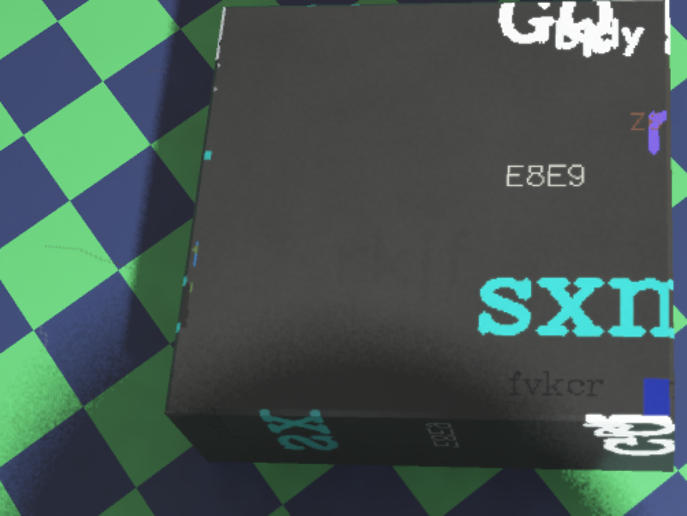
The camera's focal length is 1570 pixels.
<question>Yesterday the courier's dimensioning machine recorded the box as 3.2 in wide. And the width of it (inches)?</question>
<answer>3.2 in</answer>
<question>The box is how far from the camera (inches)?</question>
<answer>10.4 in</answer>
